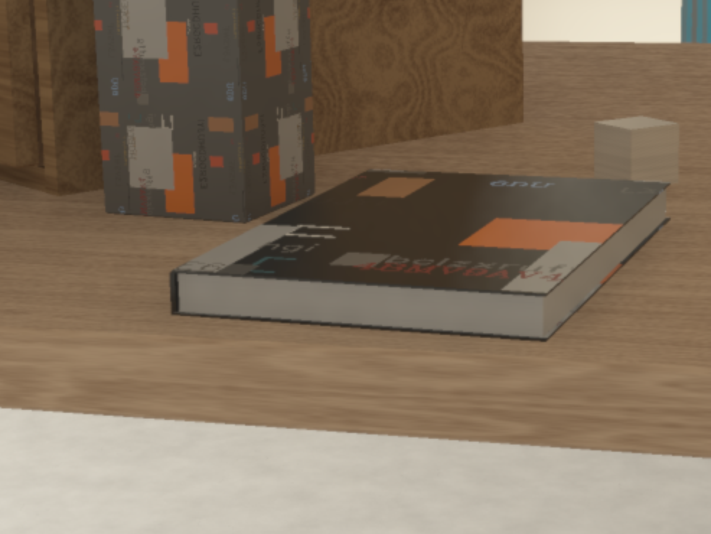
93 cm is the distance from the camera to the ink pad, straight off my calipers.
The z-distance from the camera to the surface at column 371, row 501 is 251.6 cm.
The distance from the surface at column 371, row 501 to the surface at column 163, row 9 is 174.2 cm.
